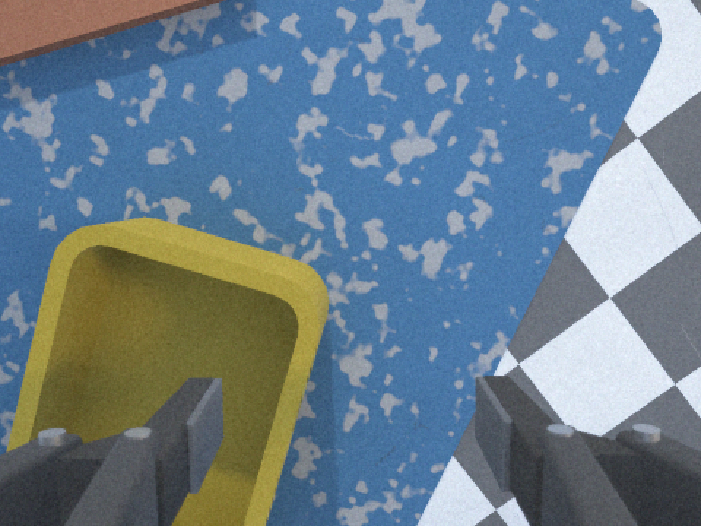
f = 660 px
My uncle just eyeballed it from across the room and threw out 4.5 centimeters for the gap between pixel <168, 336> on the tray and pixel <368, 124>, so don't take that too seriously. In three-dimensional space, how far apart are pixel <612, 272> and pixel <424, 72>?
8.4 centimeters
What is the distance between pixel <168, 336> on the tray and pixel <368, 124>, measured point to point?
9.1 centimeters
